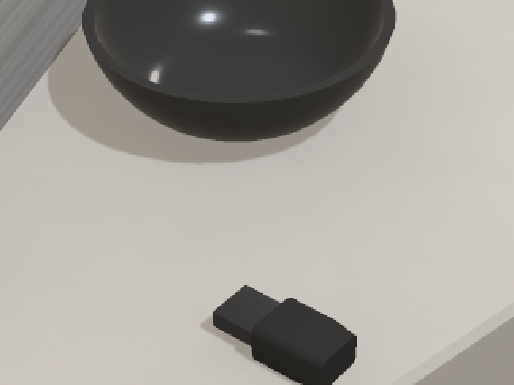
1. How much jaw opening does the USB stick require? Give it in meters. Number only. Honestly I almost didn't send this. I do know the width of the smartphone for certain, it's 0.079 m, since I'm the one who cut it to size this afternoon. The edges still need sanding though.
0.016
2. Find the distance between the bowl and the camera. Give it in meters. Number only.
0.438
